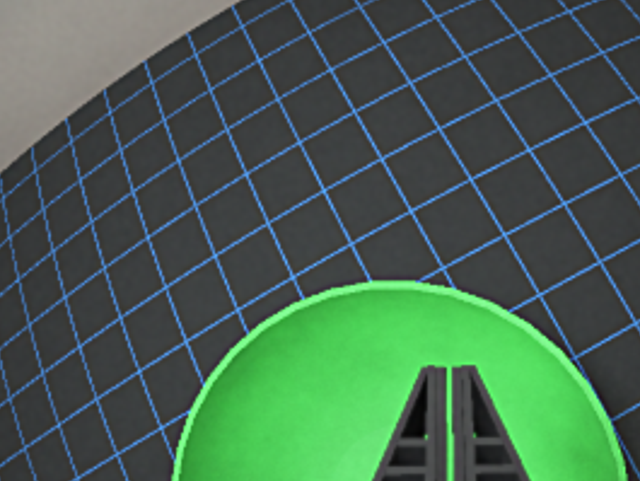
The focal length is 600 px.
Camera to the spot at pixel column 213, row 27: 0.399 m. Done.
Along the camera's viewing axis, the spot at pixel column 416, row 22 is 0.351 m out.
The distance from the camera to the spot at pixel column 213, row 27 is 0.399 m.
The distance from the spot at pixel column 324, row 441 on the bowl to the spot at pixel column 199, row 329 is 0.098 m.
